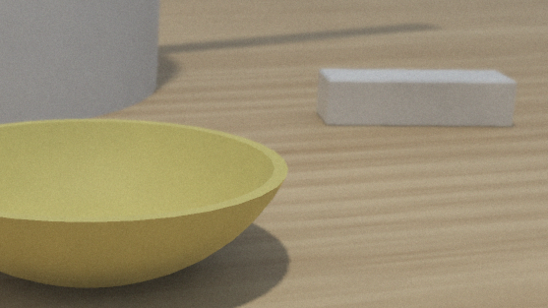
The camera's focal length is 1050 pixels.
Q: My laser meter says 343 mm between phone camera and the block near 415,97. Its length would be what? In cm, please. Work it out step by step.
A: Distance = 34.3 cm (given)
Edges: (317, 97), (515, 98)
Size in the image = sqrt((515 - 317)^2 + (98 - 97)^2) = 198 px
Real size = distance * size in the image / focal length = 34.3 * 198 / 1050 = 6.5 cm
